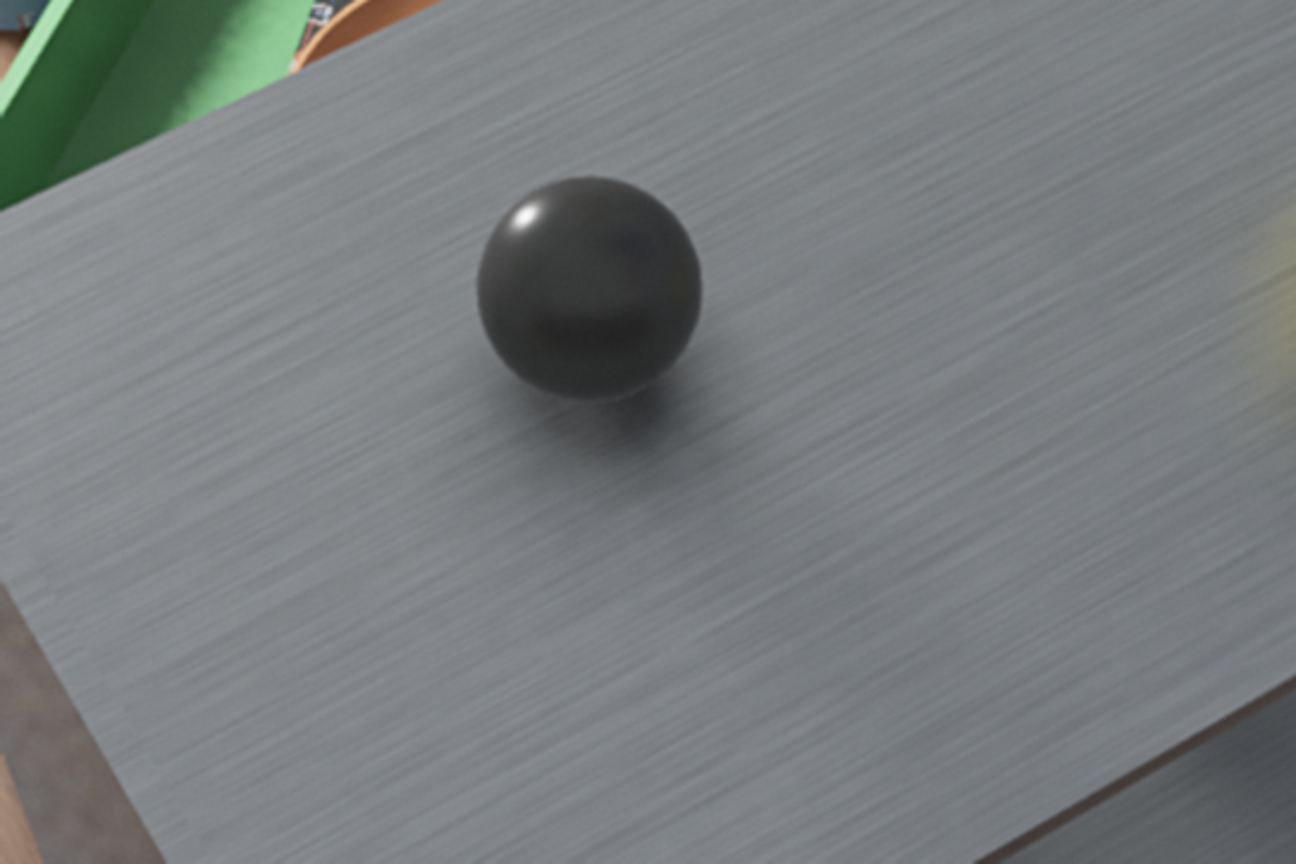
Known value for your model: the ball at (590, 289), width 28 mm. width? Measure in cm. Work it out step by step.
True size ≈ 2.8 cm, as given
There's nothing to calculate: the width is 2.8 cm.
